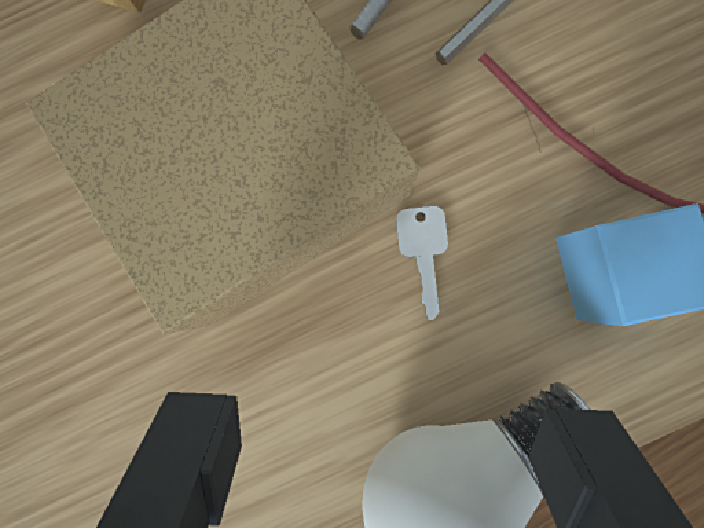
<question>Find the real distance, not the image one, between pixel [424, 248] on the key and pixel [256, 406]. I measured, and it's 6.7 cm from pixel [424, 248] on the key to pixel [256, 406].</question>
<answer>Using the given value, 6.7 cm.</answer>
